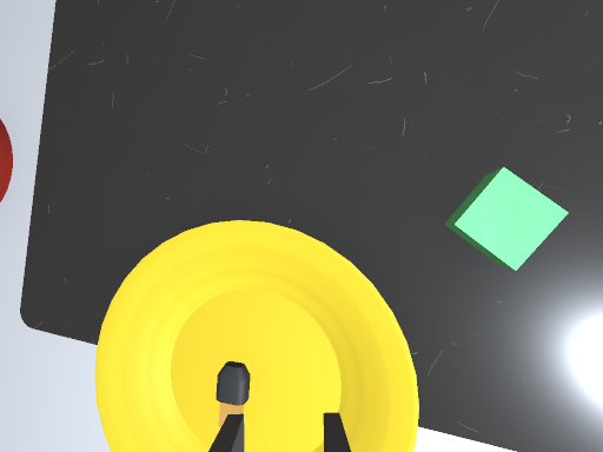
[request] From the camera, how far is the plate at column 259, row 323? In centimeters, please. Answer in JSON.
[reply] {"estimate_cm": 21.8}
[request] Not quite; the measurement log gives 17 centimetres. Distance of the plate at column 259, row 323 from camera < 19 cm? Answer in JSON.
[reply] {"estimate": true}
